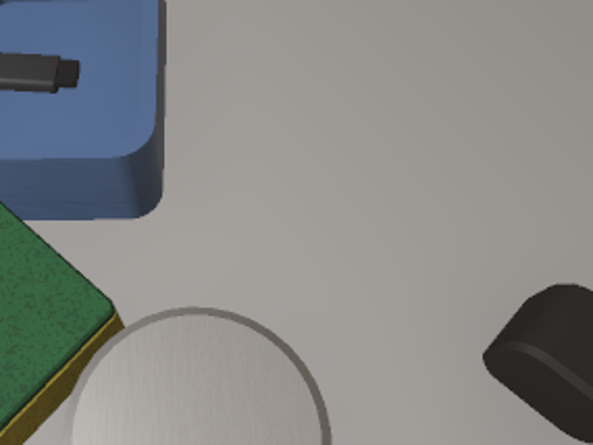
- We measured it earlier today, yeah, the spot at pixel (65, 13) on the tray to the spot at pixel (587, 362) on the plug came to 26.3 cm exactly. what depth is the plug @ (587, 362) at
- 19.3 cm
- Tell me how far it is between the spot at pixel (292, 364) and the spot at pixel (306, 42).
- 16.9 cm
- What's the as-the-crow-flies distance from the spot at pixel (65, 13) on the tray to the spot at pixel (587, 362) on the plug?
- 26.3 cm
